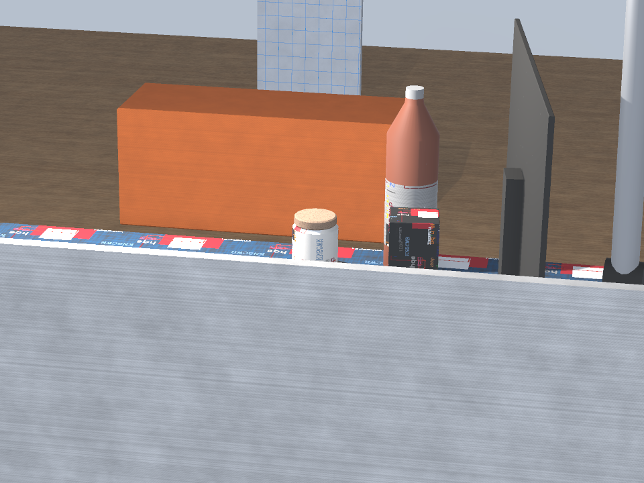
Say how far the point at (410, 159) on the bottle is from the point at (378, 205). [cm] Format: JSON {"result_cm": 204}
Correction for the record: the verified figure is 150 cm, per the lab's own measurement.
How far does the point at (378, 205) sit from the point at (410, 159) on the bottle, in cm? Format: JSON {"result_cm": 150}
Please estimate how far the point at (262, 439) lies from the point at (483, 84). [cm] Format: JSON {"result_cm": 335}
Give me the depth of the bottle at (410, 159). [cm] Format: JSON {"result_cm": 204}
